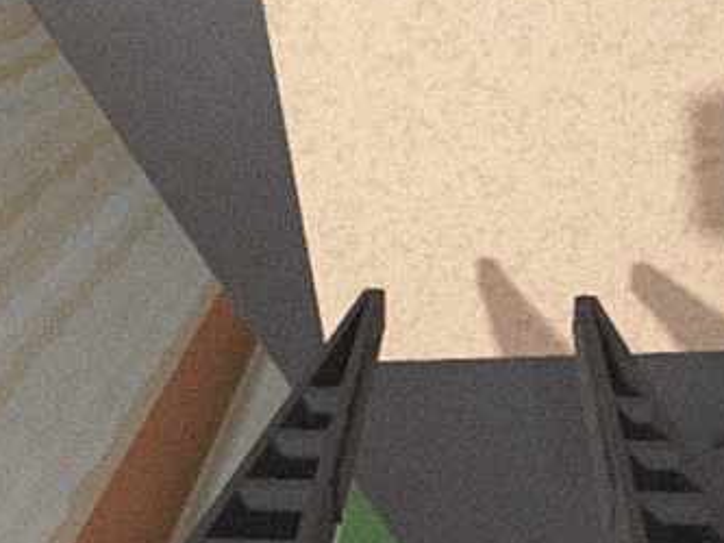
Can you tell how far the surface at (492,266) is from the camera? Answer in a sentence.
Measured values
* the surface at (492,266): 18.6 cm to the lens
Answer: You said it's 18.6 cm.
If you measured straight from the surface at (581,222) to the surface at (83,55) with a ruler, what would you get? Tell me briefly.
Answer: Straight line: 13.5 cm.
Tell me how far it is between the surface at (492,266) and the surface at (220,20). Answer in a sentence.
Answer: It comes to 9.3 cm.
